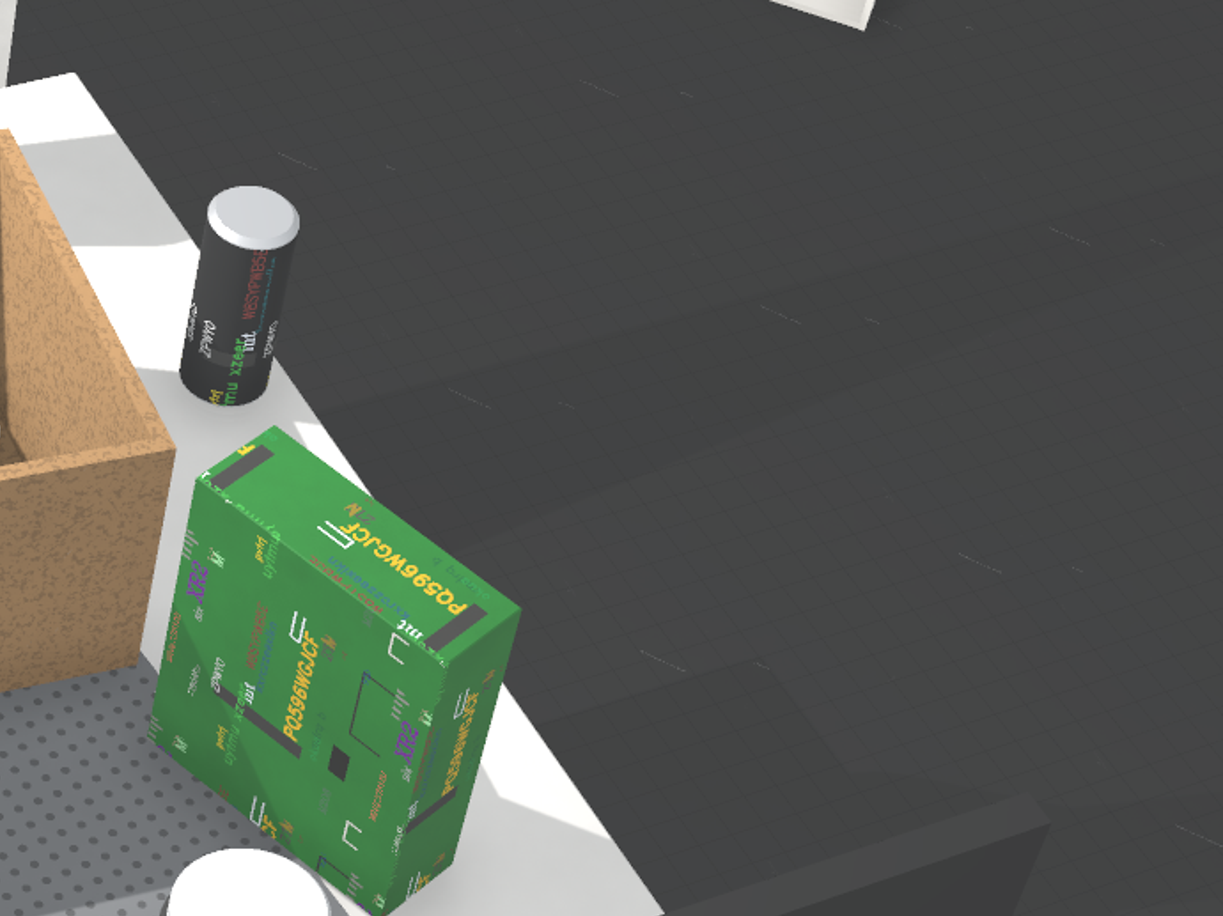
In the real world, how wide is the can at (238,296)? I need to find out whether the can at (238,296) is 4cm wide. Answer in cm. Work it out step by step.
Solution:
Depth: about 252.6 cm
Edge pixels: (193, 288), (282, 304)
Size in the image = sqrt((282 - 193)^2 + (304 - 288)^2) = 90 px
Focal length: about 4400 px
Physical size = depth * size in the image / focal length = 252.6 * 90 / 4400 = 5.2 cm
